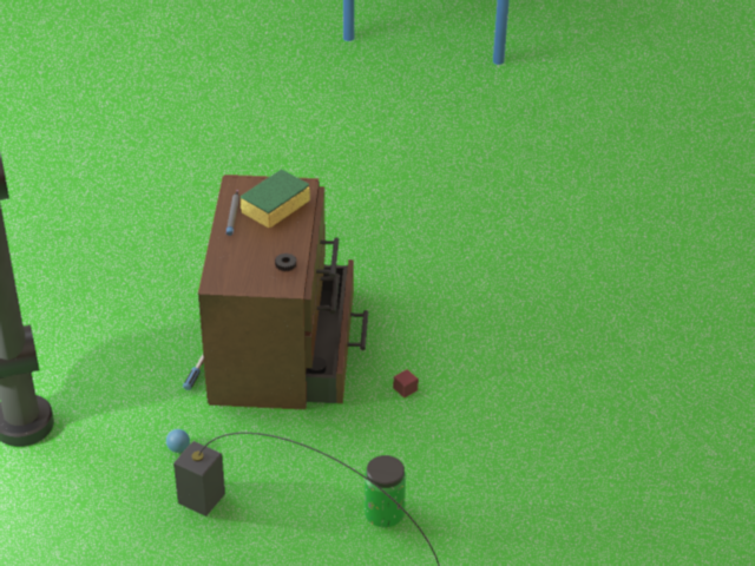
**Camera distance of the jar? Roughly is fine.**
approx. 258 cm

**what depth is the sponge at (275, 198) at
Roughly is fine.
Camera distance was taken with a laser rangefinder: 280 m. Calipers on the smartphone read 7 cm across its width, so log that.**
It looks closer to 282 cm, so I'd double-check that 280 m.

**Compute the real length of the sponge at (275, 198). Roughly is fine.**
approx. 12 cm

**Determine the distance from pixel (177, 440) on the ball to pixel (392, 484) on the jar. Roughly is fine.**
approx. 42 cm

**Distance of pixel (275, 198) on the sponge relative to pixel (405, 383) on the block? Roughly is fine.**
approx. 42 cm

